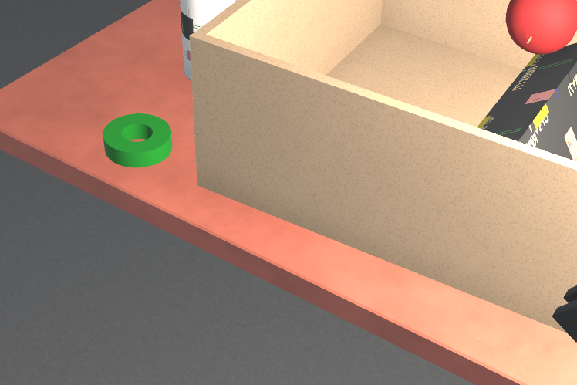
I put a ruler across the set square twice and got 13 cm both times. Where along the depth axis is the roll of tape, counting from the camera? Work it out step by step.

Real size: about 6.9 cm
Edge pixels: (103, 140), (171, 140)
Size in the image = 171 - 103 = 68 px
Focal length: about 1030 px
Depth = focal length * real size / size in the image = 1030 * 6.9 / 68 = 104.5 cm
